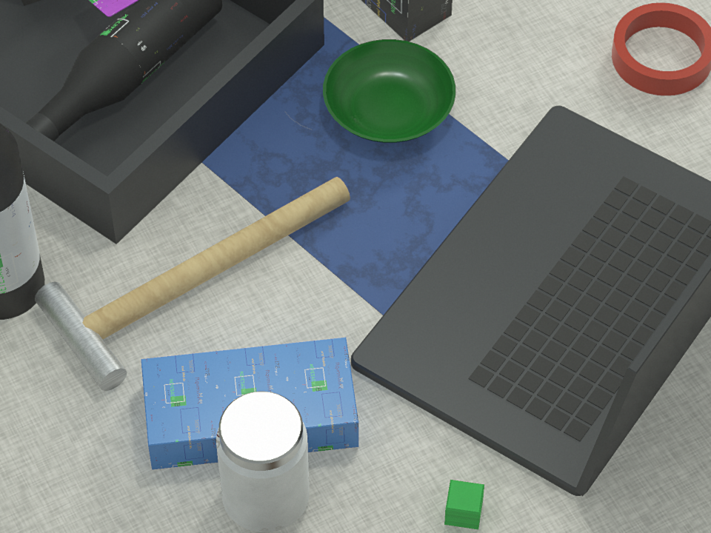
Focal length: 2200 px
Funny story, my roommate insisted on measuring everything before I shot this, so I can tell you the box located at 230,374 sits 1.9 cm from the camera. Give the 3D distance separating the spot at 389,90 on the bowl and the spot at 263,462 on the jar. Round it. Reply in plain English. Around 0.5 metres.
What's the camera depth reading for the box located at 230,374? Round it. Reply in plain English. 1.9 cm can't be right. It looks like about 1.9 metres.
